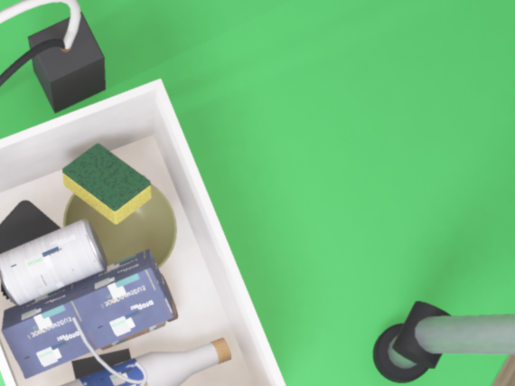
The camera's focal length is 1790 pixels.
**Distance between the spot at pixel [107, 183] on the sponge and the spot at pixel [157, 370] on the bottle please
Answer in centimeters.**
24cm

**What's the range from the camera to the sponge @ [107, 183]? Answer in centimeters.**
217cm

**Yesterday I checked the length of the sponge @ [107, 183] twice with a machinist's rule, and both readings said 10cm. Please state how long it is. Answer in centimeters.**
10cm

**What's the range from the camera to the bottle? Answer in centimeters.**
218cm

